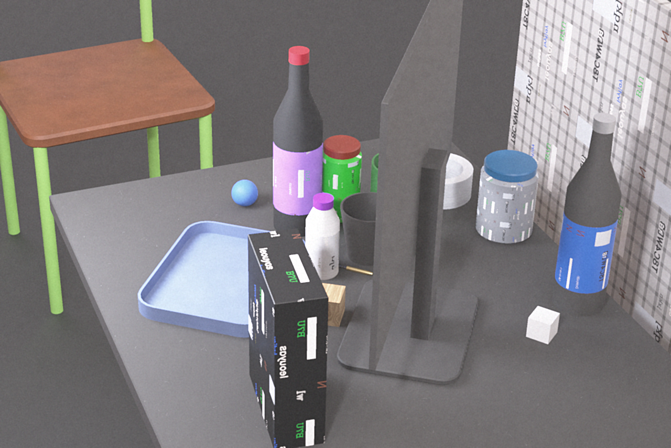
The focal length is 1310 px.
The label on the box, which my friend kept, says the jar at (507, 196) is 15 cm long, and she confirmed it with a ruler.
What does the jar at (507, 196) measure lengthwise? 15 cm
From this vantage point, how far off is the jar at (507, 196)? 205 cm
